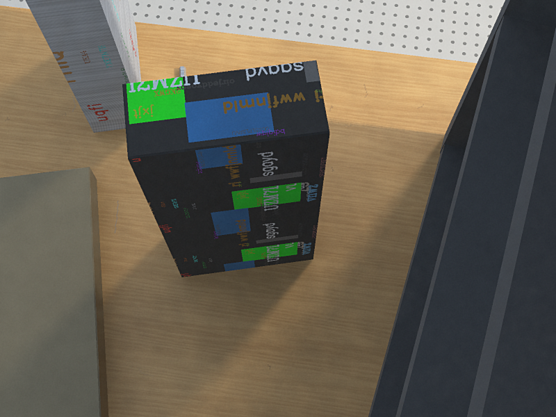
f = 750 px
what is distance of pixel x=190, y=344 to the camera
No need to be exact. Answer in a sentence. It's roughly 0.49 meters from the lens.
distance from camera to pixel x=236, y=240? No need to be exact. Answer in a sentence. The depth is 0.45 meters.
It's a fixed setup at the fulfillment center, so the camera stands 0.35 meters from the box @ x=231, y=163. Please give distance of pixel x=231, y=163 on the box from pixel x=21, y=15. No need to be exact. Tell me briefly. 0.32 meters
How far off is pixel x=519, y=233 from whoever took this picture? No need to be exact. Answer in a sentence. It's 0.19 meters away.
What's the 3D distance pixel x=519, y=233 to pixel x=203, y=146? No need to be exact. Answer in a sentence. I get 0.18 meters.
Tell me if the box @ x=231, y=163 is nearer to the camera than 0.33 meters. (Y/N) N
